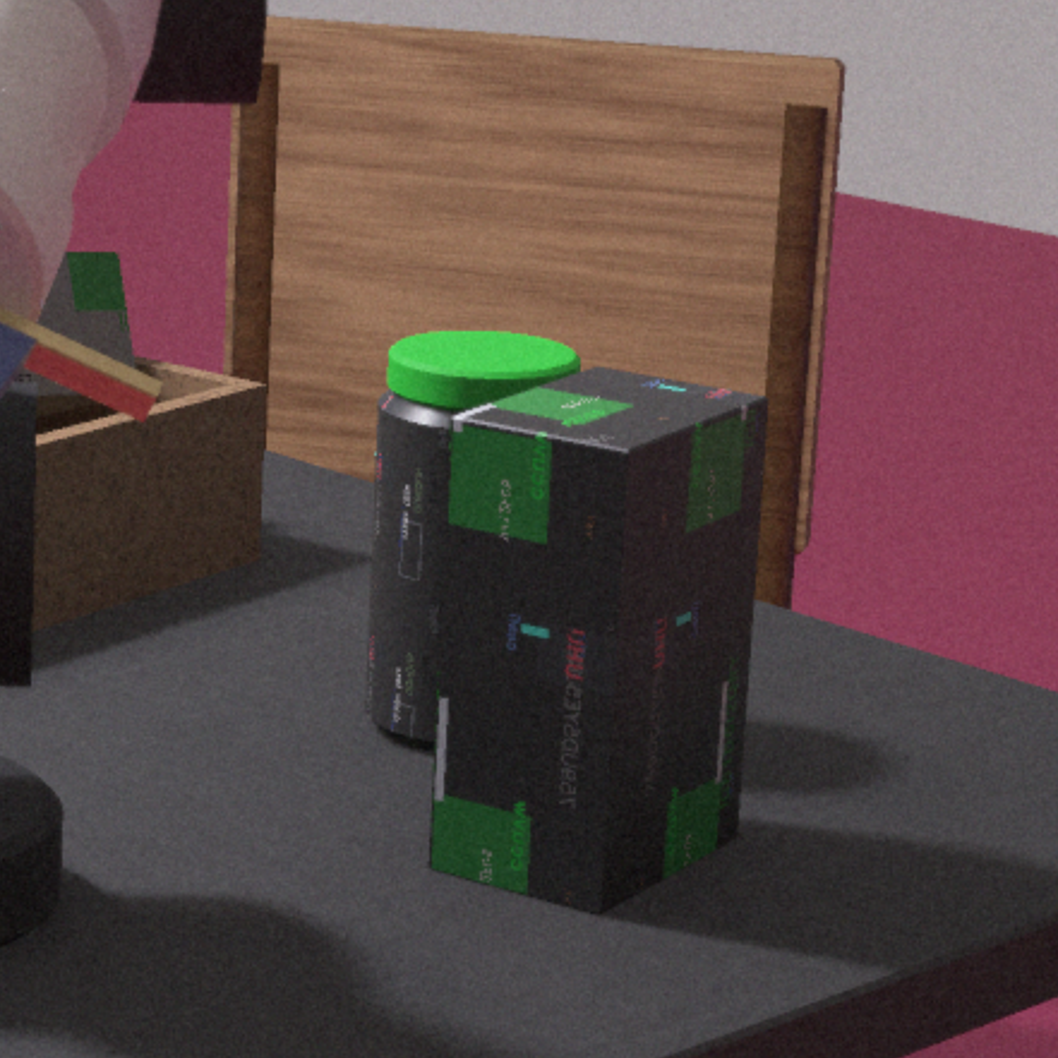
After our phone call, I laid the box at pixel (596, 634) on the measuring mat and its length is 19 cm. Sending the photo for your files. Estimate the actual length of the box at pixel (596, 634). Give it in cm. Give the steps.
Physical span ≈ 19.0 cm (given)
So the length is 19.0 cm.
